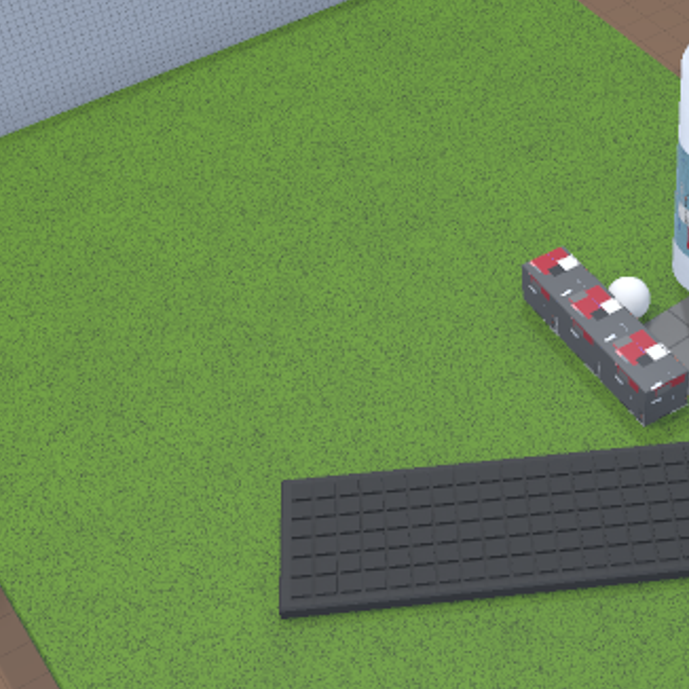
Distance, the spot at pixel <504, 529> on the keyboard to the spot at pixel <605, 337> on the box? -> 0.21 m
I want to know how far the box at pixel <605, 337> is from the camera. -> 1.34 m
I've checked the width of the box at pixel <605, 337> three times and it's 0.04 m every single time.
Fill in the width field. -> 0.04 m
